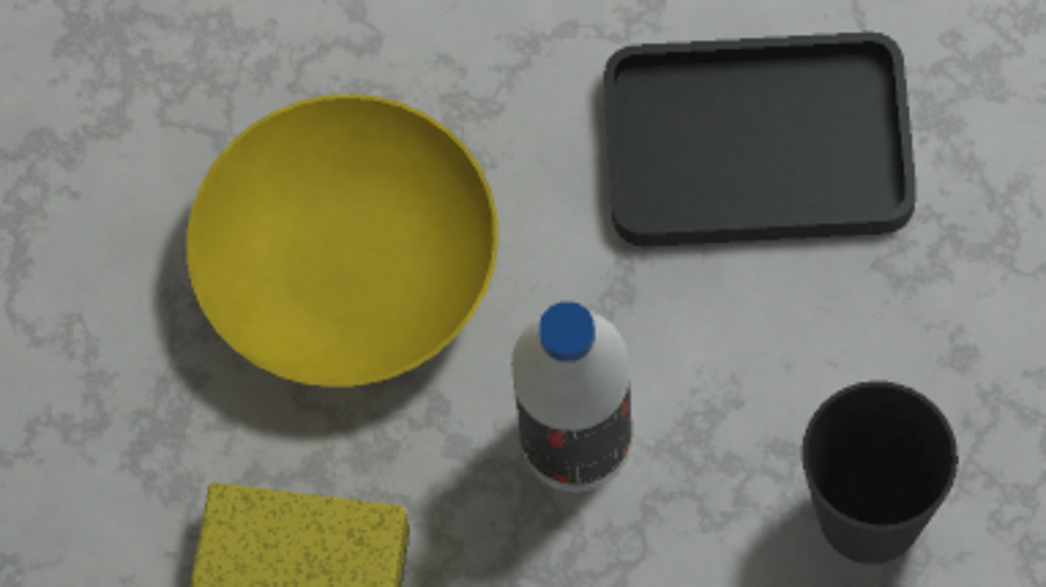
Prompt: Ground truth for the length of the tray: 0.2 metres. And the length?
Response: 0.2 metres.

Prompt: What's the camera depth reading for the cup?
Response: 2.3 metres.

